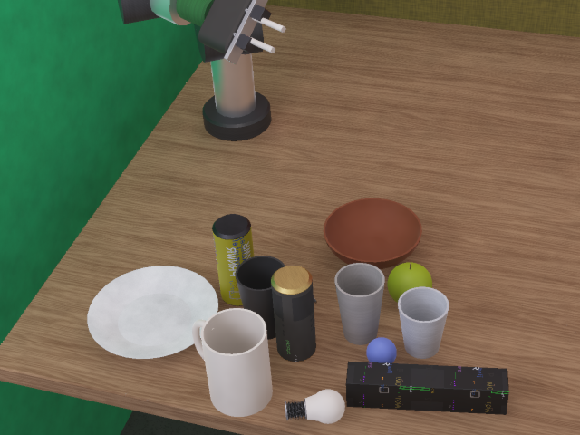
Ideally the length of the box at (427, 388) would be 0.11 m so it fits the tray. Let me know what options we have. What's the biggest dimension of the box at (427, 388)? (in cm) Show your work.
Distance ≈ 128.5 cm
Edges: (346, 384), (509, 391)
Size in the image = √((509 - 346)² + (391 - 384)²) = 163 px
Focal length ≈ 1030 px
Real size = distance × size in the image / focal length = 128.5 × 163 / 1030 = 20.3 cm
